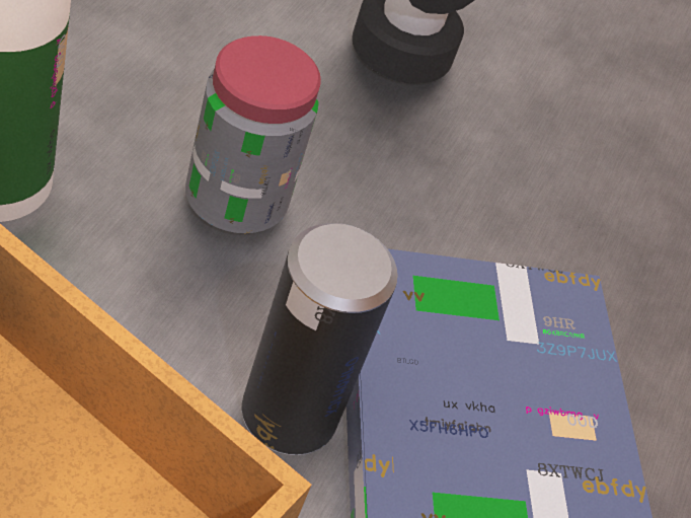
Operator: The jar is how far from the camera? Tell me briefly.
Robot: The jar sits about 0.703 metres away.
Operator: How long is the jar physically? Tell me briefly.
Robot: About 0.119 metres.
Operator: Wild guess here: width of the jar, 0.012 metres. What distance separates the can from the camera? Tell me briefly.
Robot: 0.594 metres from the camera.
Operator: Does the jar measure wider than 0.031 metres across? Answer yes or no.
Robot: Yes
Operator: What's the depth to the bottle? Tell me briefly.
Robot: Approximately 0.638 metres.
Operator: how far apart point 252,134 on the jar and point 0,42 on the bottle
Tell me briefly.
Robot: Just about 0.147 metres.
